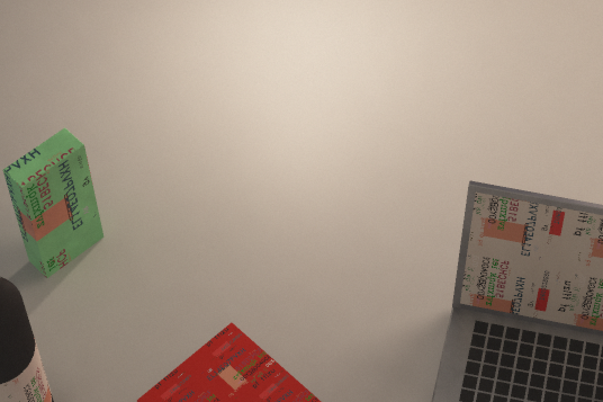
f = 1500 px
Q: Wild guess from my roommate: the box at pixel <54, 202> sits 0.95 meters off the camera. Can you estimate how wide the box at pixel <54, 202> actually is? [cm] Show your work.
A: Depth ≈ 176.7 cm
Edges: (16, 214), (93, 192)
Span in the image = √((93 − 16)² + (214 − 192)²) = 80 px
Real span = depth × span in the image ÷ focal length = 176.7 × 80 ÷ 1500 = 9.4 cm
